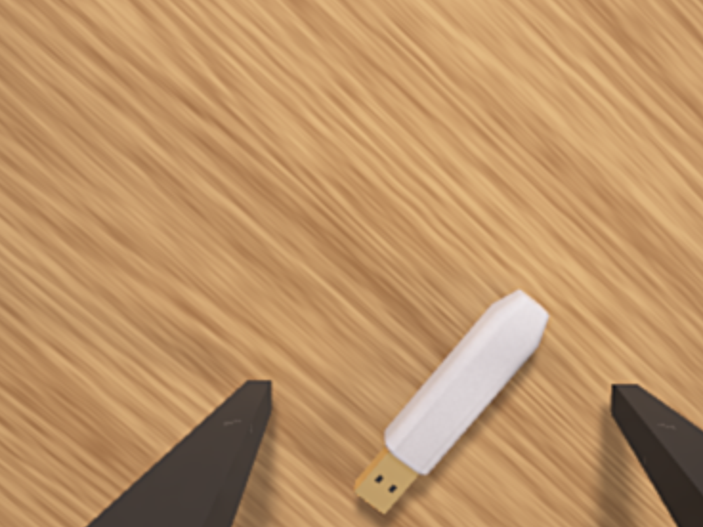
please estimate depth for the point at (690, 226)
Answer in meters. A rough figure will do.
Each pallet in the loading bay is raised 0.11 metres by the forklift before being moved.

About 0.16 metres

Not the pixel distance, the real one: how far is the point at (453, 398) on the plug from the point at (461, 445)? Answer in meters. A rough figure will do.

About 0.02 metres

